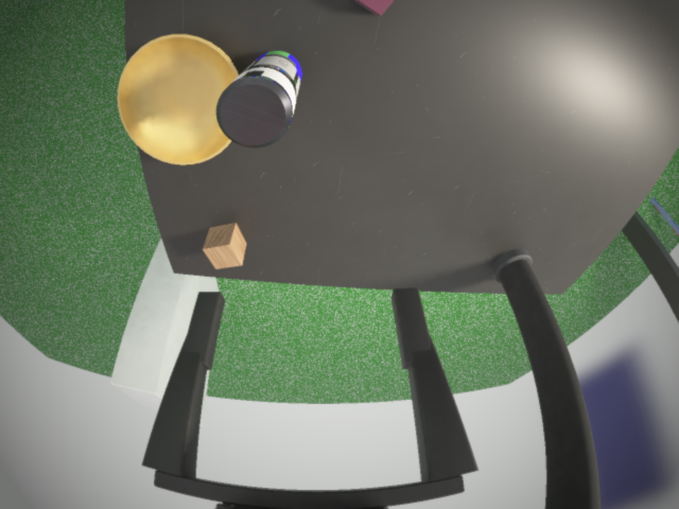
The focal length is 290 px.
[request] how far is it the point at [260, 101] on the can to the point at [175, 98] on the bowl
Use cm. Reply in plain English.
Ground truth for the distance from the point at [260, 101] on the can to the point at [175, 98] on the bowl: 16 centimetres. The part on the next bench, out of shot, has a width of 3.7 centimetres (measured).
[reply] I'll go with the given 16 centimetres.
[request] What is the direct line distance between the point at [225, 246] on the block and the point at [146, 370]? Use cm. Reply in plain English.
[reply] Straight line: 68.3 centimetres.
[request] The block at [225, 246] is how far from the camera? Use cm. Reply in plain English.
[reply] 33.6 centimetres from the camera.
